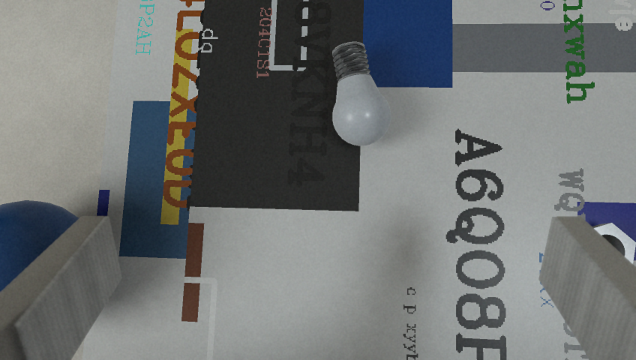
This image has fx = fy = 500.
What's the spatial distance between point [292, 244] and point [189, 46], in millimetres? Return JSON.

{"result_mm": 85}

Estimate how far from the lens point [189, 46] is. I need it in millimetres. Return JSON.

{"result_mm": 189}

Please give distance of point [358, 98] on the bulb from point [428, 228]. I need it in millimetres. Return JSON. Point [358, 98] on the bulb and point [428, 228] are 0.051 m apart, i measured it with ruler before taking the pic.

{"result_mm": 51}

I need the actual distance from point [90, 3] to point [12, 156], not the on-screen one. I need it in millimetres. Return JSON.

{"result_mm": 67}

